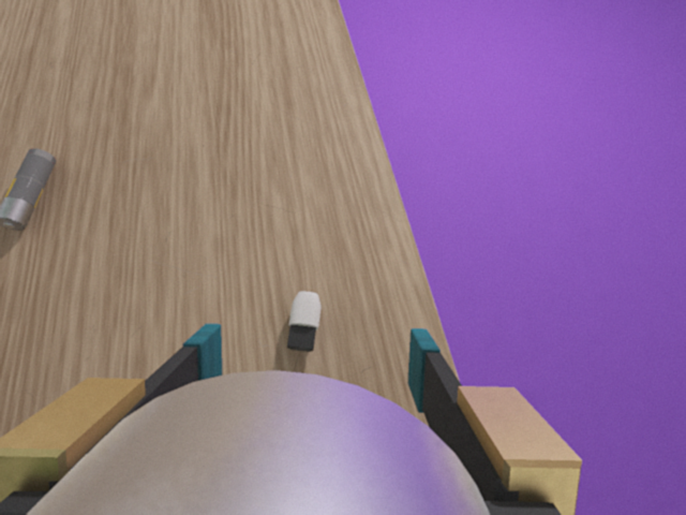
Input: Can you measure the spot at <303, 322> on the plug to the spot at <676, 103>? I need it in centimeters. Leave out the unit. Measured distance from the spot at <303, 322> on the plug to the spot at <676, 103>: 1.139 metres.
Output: 113.9
